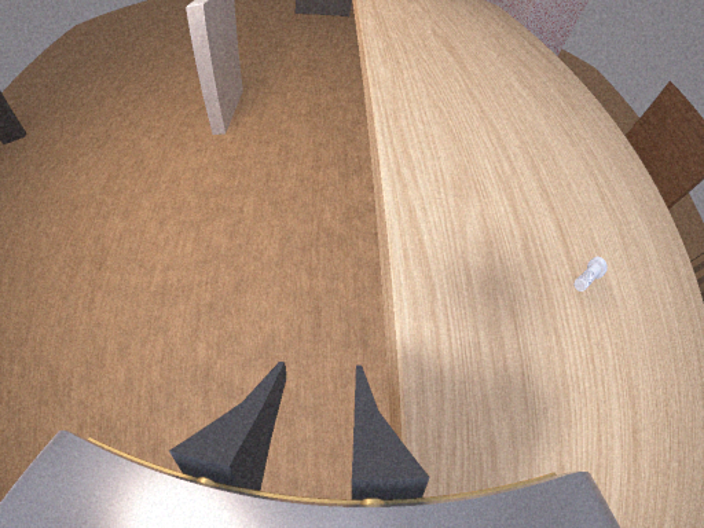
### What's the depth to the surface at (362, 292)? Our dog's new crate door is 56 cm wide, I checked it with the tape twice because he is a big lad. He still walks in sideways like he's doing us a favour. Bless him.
96.6 cm

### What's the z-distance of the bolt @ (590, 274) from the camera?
19.6 cm

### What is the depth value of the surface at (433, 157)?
24.3 cm

